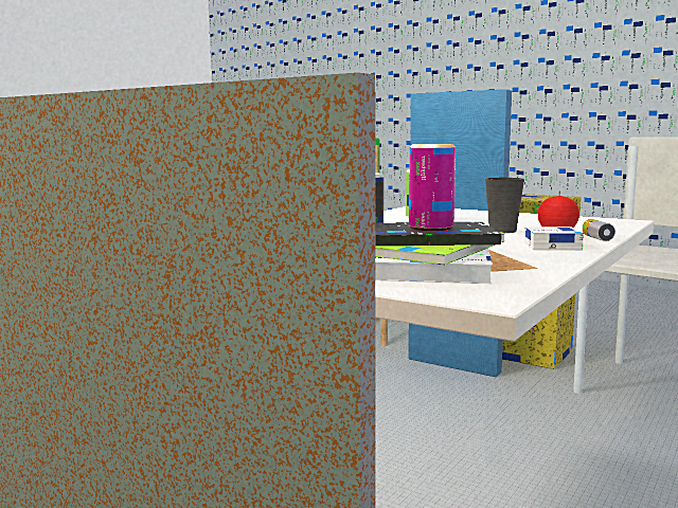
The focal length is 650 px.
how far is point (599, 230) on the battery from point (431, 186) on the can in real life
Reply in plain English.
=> About 15.9 in apart.
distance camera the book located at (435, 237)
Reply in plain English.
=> I'd estimate 35.6 in.
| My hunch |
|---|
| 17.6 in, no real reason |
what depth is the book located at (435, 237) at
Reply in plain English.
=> Roughly 35.6 in from the viewpoint.
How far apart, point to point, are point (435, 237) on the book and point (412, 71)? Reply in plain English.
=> Just about 153.4 in.
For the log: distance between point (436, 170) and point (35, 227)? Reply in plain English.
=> They're about 20.8 in apart.
